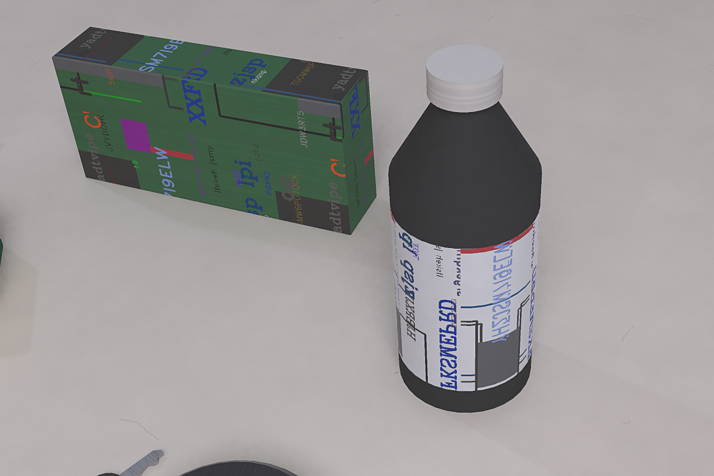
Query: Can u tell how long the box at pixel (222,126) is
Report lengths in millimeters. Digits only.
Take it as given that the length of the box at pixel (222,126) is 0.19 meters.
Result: 190
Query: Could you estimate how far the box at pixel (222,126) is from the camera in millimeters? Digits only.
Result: 580
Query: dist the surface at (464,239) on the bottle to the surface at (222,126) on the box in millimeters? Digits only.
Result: 211
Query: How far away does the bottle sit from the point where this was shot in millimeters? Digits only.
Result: 418
